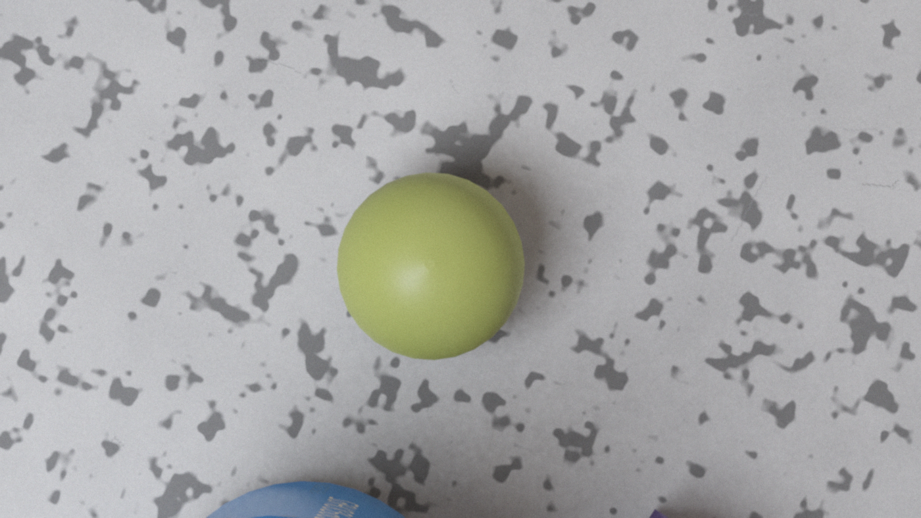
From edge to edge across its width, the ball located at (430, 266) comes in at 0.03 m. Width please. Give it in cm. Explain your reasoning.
Physical size ≈ 3.0 cm (your figure)
No estimate is needed, so the answer is 3.0 cm.
